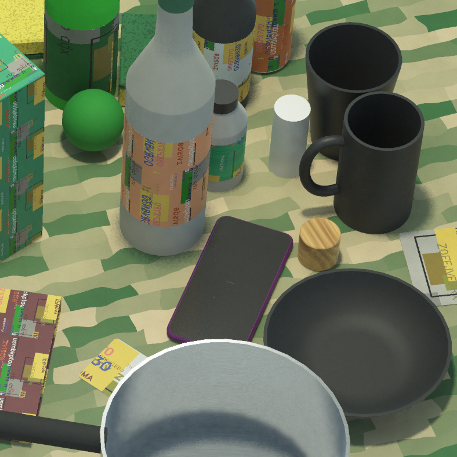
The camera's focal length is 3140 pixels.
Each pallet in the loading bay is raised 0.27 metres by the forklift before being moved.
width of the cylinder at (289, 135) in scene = 0.03 metres
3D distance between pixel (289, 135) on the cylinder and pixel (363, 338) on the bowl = 0.2 metres
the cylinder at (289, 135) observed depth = 2.8 metres
